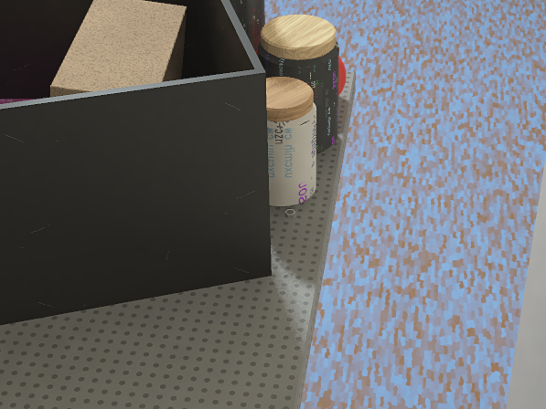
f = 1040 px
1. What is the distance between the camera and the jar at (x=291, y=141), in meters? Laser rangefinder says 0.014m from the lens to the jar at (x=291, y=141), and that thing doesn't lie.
0.014m can't be right. It looks like about 1.017m.
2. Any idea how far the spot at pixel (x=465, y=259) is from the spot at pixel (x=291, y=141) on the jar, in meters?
approximately 1.492m
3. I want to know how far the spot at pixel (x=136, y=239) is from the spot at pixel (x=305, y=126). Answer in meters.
approximately 0.21m
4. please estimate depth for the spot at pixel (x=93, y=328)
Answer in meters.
approximately 0.932m
